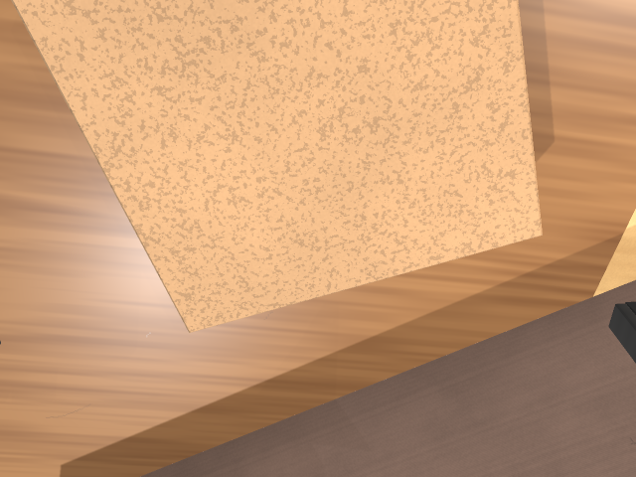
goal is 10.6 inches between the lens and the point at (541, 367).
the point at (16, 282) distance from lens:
8.3 inches
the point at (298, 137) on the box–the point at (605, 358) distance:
5.5 inches
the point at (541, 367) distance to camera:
8.6 inches
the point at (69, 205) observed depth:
7.8 inches
